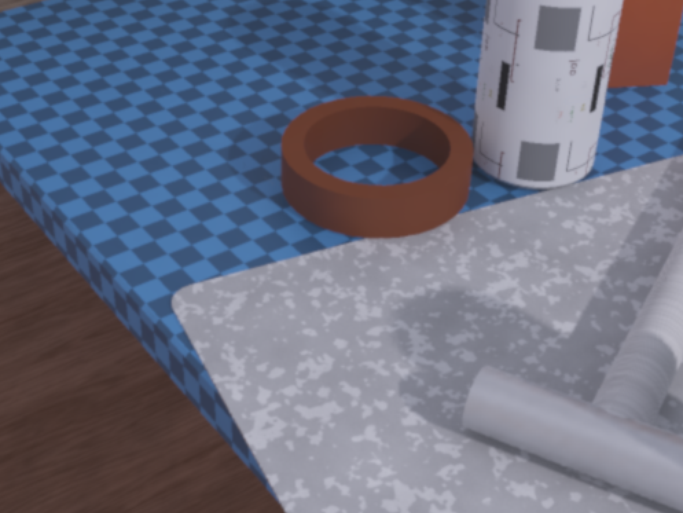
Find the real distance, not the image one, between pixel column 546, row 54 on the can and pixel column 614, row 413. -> 19.5 cm.
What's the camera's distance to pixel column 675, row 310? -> 52.2 cm.
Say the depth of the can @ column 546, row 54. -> 58.5 cm.
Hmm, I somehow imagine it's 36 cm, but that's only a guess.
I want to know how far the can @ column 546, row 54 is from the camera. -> 58.5 cm.
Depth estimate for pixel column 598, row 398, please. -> 48.4 cm.
